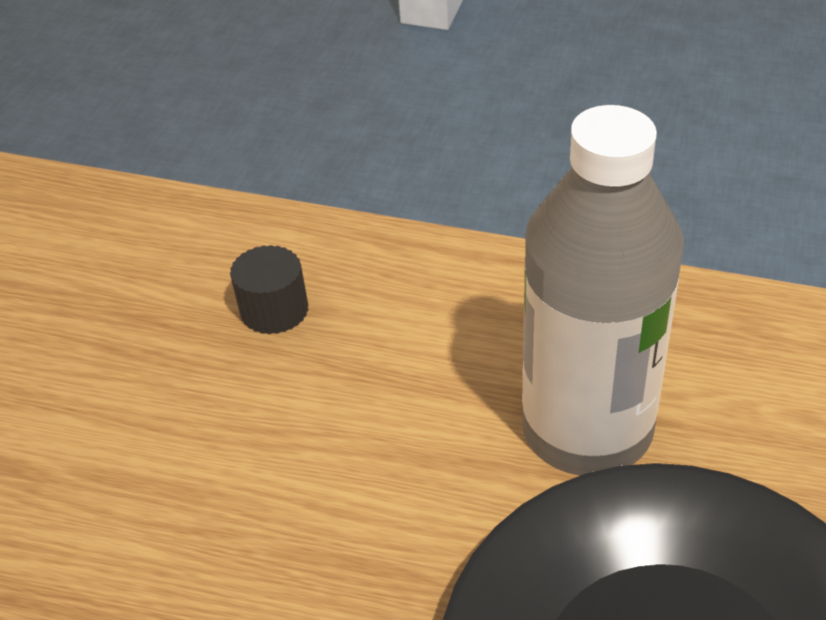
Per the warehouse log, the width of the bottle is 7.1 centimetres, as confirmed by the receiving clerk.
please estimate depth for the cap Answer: 64.1 centimetres
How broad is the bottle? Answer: 7.1 centimetres
